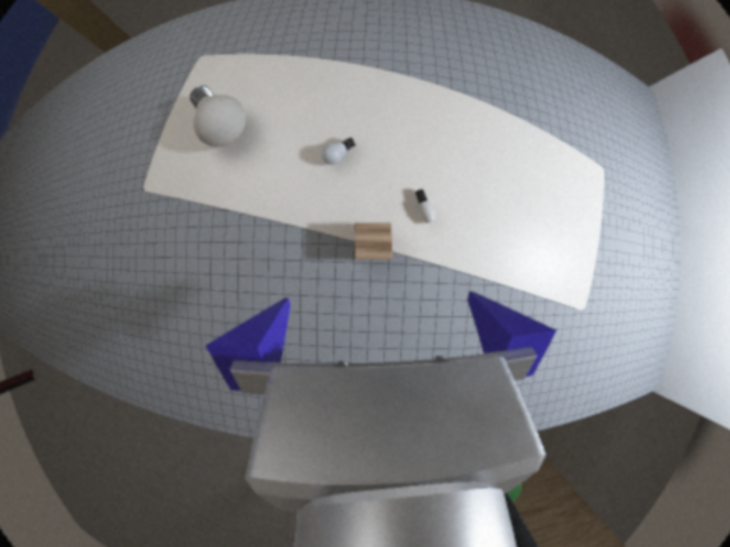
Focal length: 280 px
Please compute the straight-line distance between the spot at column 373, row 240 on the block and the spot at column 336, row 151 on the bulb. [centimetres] 9
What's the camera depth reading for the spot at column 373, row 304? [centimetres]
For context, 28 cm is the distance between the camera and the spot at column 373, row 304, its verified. 28
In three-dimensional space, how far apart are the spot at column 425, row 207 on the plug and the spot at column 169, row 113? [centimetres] 35
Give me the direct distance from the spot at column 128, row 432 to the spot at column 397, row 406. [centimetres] 211
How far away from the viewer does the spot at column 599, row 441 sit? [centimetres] 117
